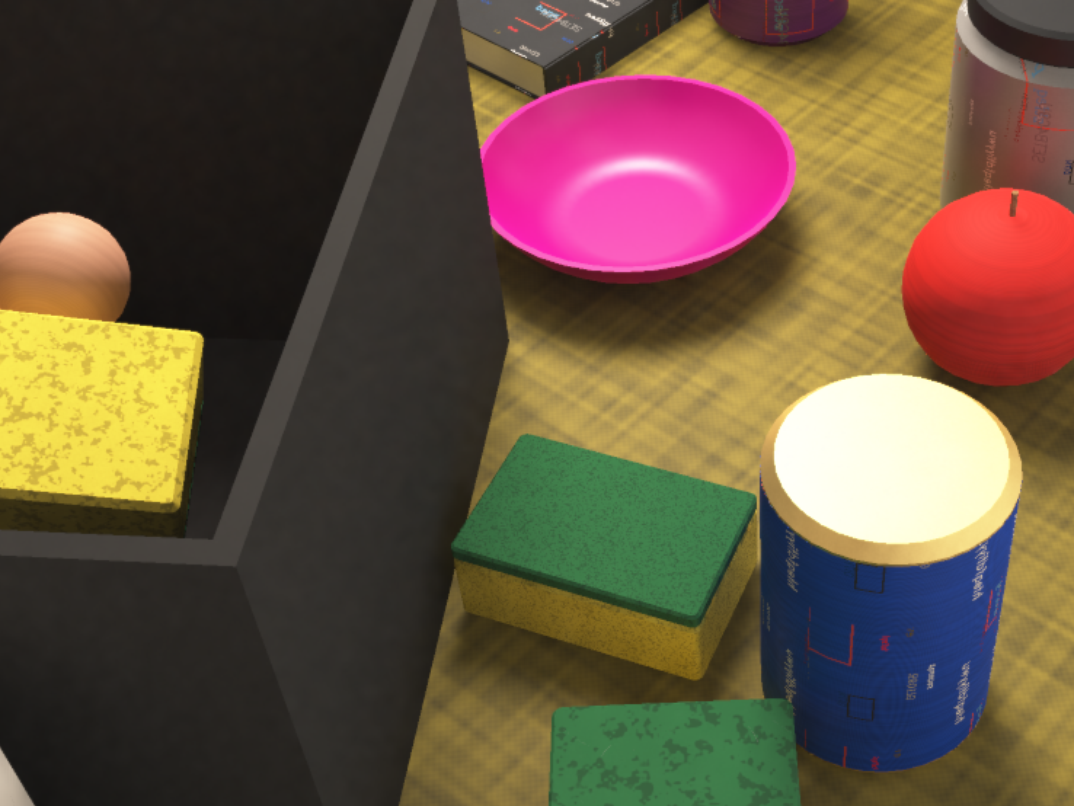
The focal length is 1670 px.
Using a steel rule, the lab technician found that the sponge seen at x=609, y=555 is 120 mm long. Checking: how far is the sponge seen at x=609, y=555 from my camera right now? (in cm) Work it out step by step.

True span ≈ 12.0 cm, as given
Edge pixels: (472, 511), (741, 592)
Span in pixels = √((741 - 472)² + (592 - 511)²) = 281 px
Depth = focal length · true span / span in pixels = 1670 · 12.0 / 281 = 71.3 cm
